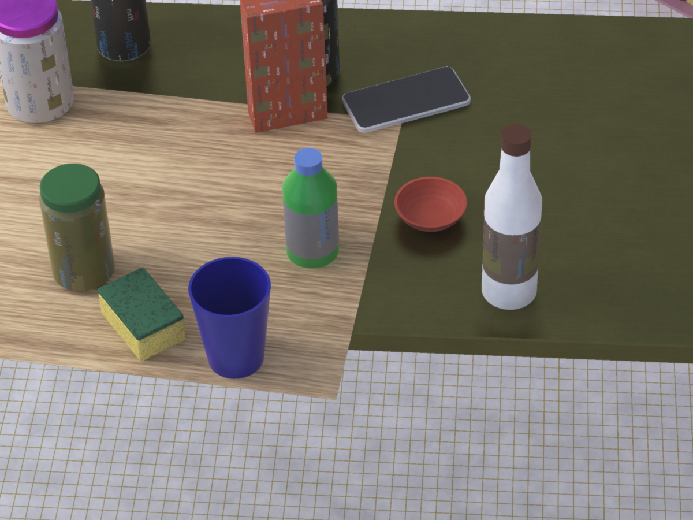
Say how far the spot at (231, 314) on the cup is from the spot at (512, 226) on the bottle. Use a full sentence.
In the real scene, the spot at (231, 314) on the cup and the spot at (512, 226) on the bottle are separated by 1 foot, point to point.
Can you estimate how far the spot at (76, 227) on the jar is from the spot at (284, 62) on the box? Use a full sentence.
Taking depth into account, the spot at (284, 62) on the box and the spot at (76, 227) on the jar are 1.1 feet apart.
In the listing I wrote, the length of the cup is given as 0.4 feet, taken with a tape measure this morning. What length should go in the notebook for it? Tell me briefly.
Along its longest axis, the cup measures 0.4 feet.
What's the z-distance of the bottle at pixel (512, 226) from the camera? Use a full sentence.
The bottle at pixel (512, 226) has a depth from the camera of 7 feet.
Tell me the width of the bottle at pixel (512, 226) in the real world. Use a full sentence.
The width across the bottle at pixel (512, 226) works out to 0.2 feet.
